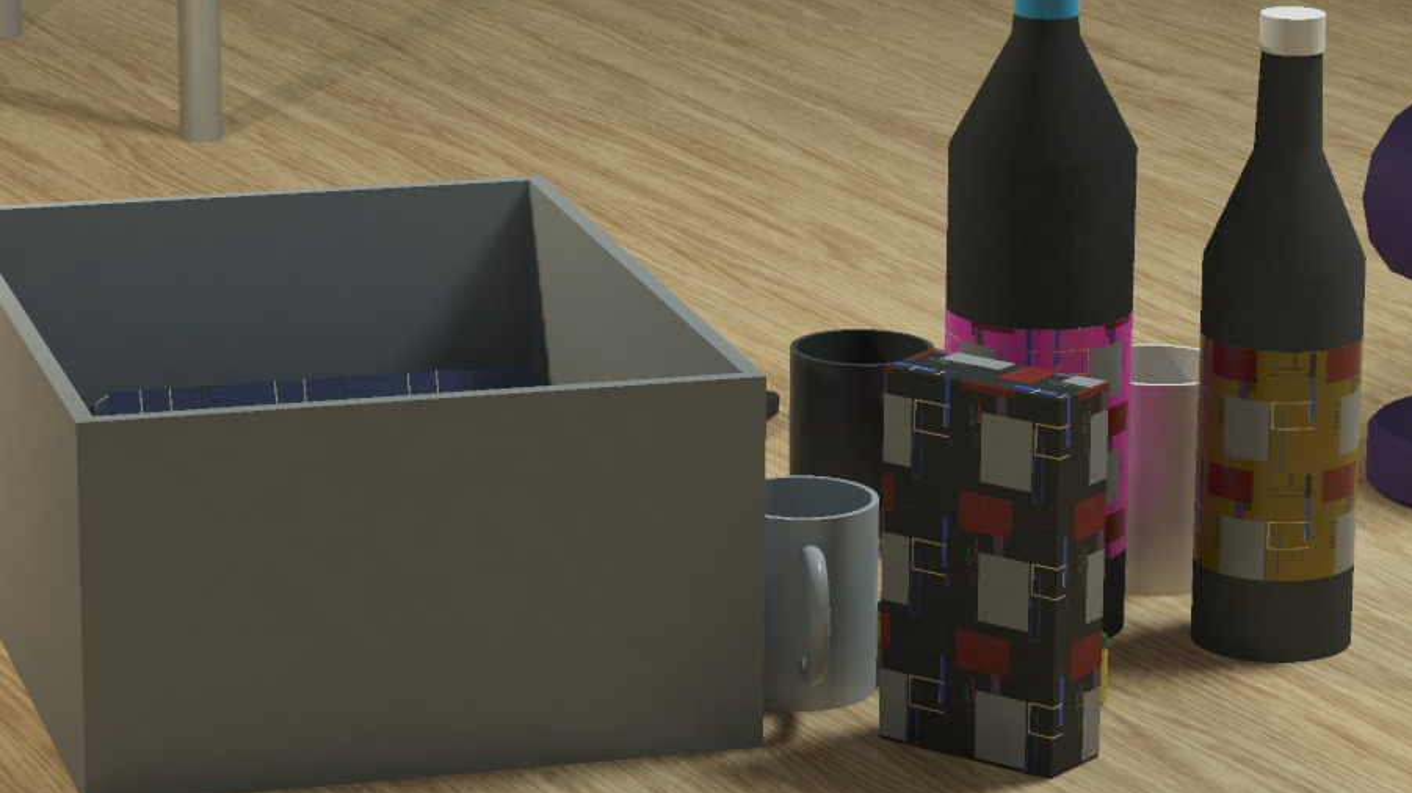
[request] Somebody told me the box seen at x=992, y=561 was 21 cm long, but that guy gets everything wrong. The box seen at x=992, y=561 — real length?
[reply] around 18 cm
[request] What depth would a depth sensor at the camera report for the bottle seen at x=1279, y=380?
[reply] around 245 cm
